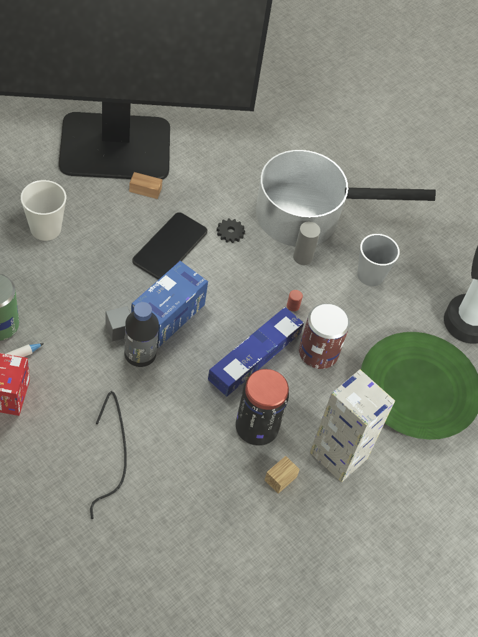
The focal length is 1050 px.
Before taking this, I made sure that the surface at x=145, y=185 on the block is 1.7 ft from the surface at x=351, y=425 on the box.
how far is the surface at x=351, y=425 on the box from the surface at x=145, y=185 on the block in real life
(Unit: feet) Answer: 1.7
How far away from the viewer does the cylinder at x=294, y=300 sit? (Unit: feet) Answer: 4.7
